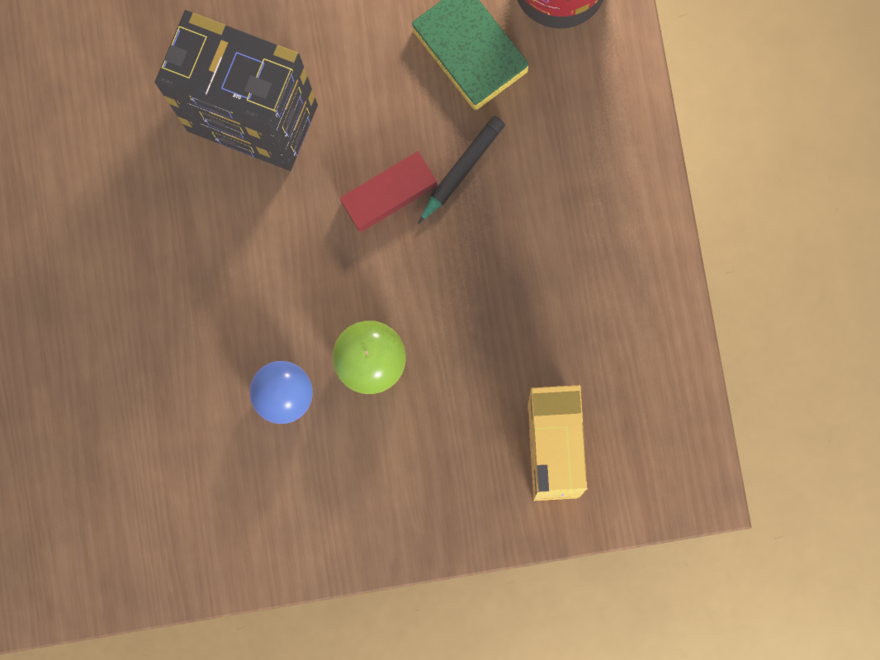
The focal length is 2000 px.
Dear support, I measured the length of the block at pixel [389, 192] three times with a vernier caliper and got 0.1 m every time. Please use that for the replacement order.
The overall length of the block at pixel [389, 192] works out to 0.1 m.
